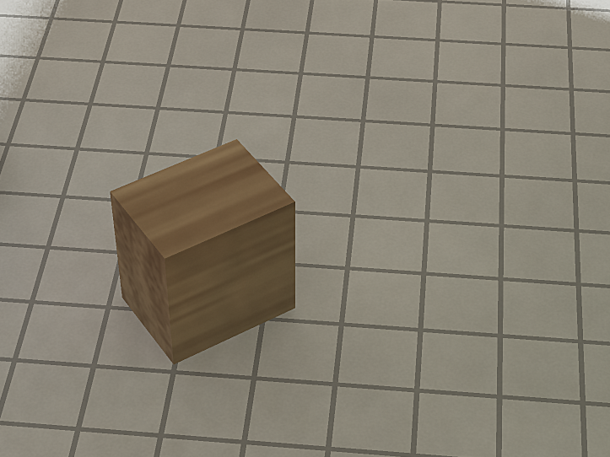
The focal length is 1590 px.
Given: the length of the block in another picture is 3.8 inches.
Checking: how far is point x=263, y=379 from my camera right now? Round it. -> Roughly 15 inches.
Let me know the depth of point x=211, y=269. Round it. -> Roughly 14 inches.
